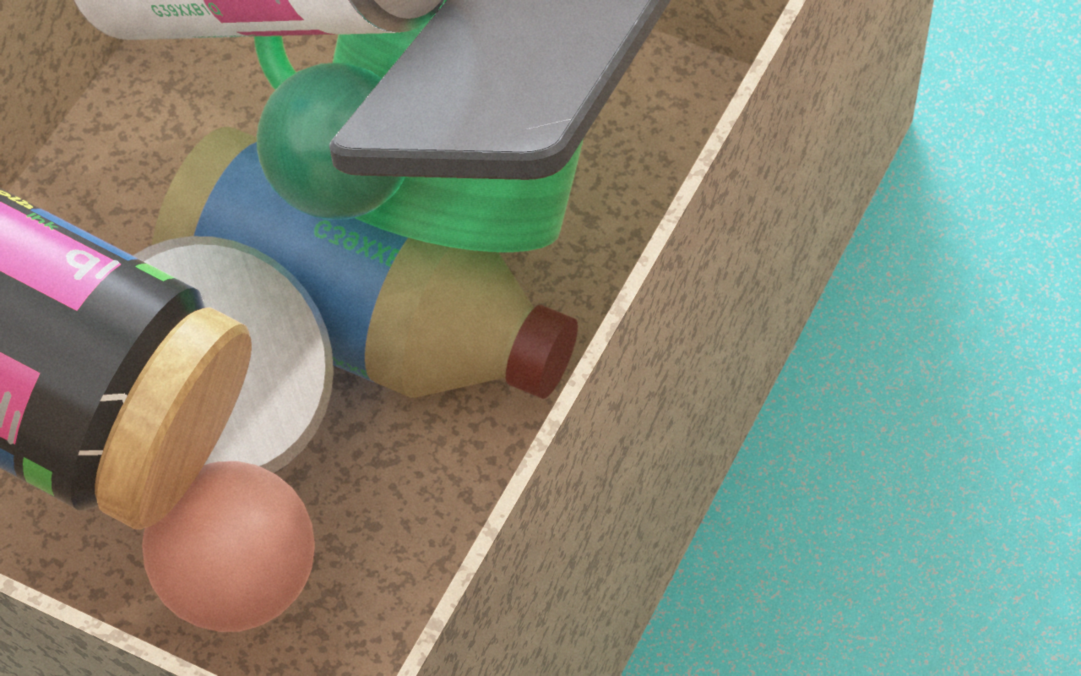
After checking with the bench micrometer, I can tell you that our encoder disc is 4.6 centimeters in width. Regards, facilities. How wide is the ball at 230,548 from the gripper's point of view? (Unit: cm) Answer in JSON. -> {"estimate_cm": 5.3}
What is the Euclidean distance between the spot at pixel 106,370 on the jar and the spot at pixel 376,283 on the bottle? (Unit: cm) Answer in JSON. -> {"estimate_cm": 15.1}
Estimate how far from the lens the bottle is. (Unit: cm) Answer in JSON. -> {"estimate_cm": 80.9}
